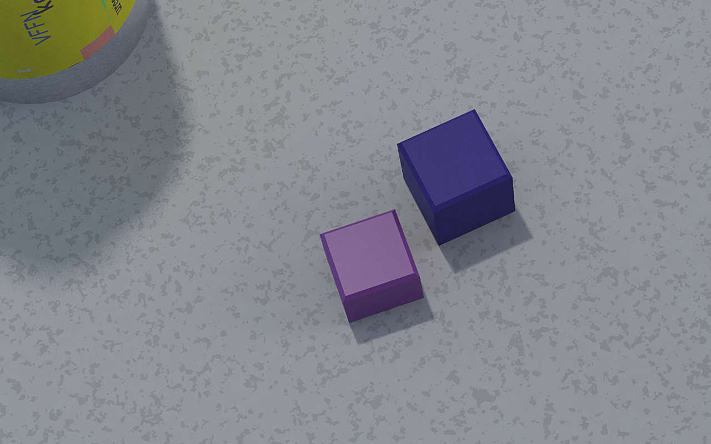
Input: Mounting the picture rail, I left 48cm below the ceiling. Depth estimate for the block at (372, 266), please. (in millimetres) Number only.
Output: 526
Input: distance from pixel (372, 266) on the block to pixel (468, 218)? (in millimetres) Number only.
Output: 31
